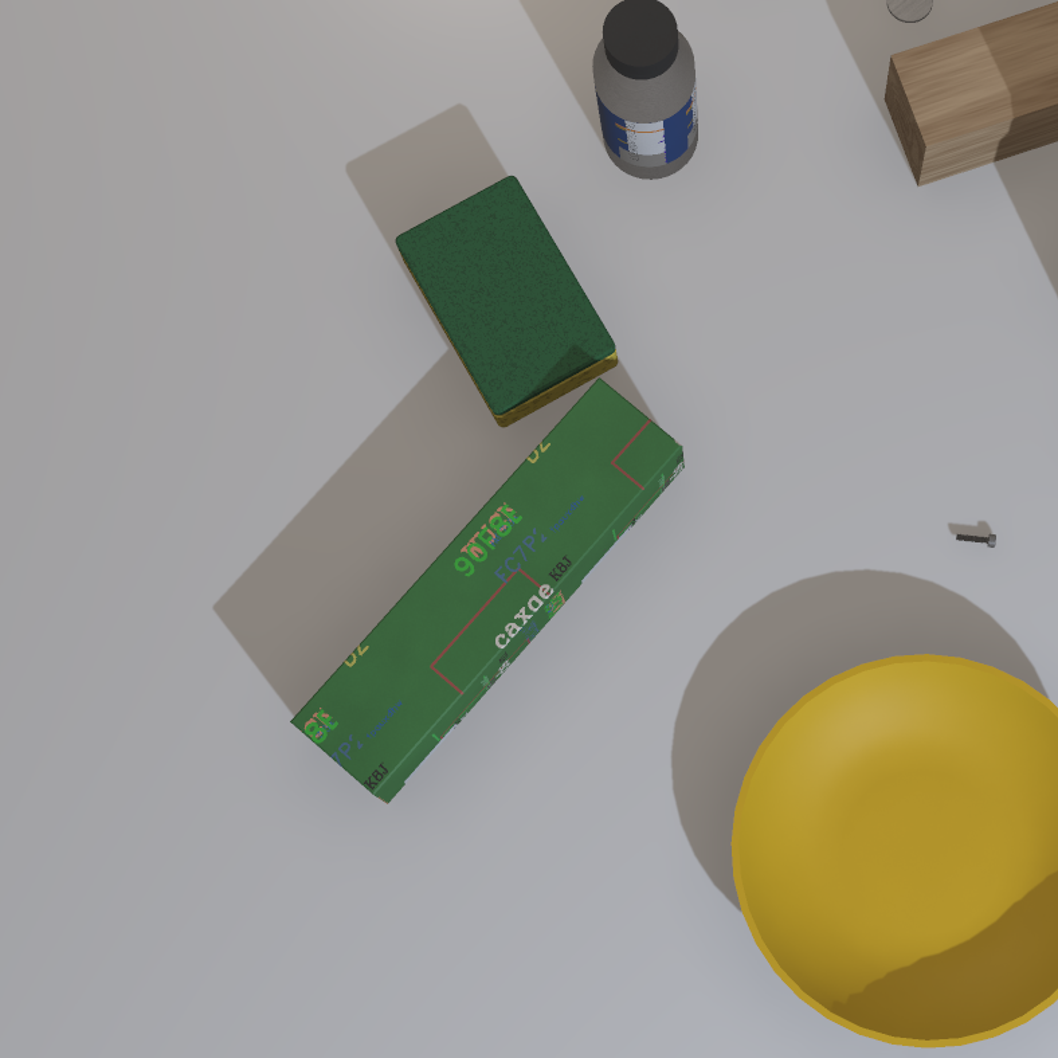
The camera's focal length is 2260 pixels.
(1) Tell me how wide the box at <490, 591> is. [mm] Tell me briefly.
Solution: Probably around 50mm.
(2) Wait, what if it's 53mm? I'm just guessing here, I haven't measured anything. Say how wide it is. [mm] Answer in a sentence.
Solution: My estimate is 50mm.
